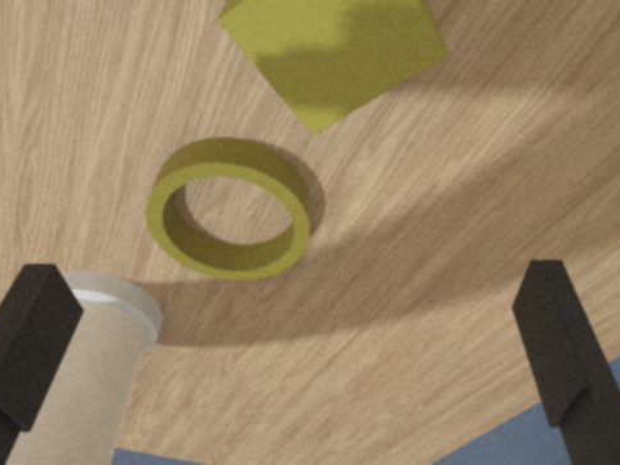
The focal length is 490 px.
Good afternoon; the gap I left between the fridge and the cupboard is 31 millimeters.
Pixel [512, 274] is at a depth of 341 millimeters.
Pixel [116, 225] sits 322 millimeters from the camera.
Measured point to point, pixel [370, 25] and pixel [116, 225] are 219 millimeters apart.
